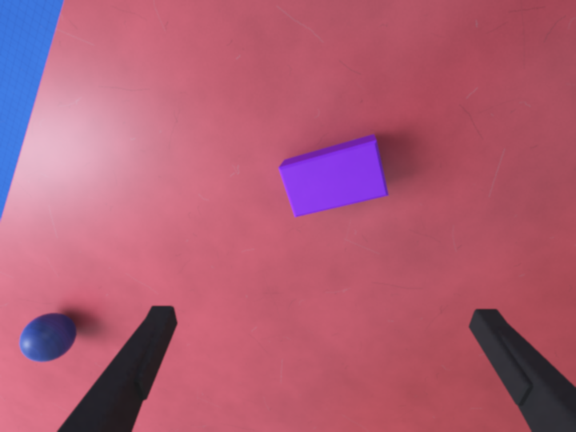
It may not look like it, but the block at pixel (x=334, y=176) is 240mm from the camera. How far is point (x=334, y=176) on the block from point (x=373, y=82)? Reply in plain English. I get 73mm.
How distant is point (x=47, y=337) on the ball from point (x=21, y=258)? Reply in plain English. Straight line: 94mm.
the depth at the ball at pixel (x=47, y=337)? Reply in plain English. 350mm from the camera.
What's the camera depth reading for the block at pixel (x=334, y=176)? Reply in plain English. It's 240mm away.
